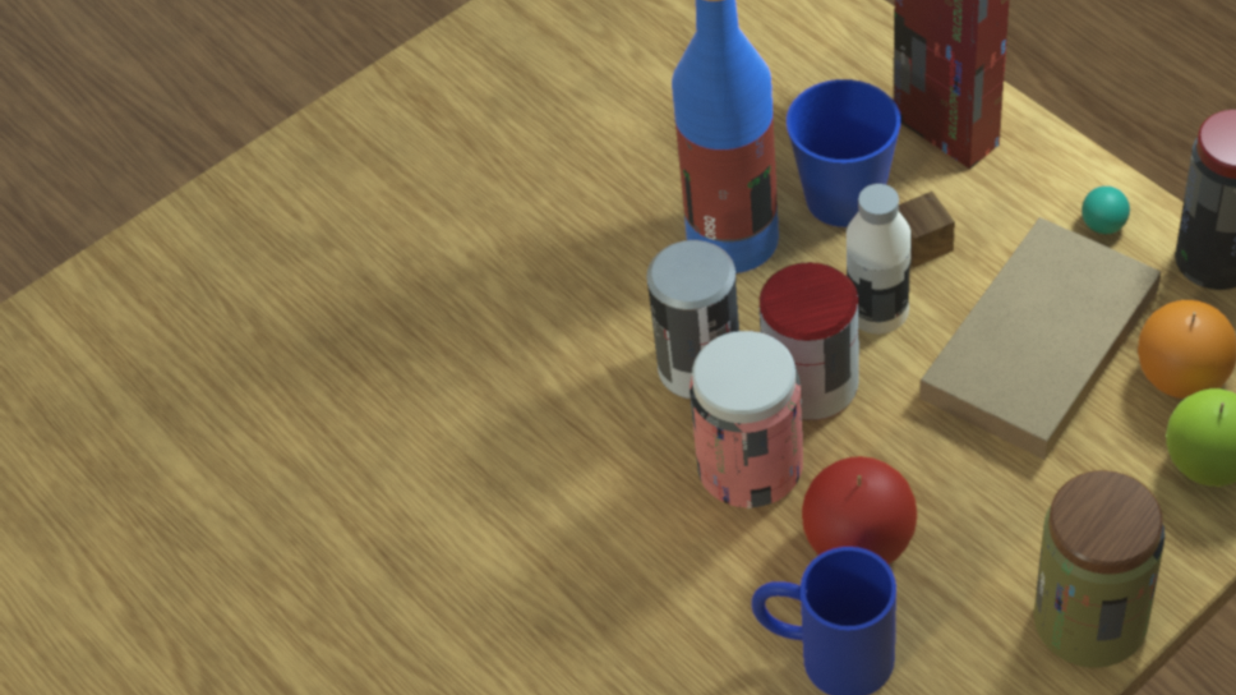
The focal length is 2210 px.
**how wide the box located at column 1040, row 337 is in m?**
0.12

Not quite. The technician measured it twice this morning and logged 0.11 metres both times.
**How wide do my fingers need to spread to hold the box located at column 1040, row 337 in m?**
0.11

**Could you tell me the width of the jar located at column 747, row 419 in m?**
0.07

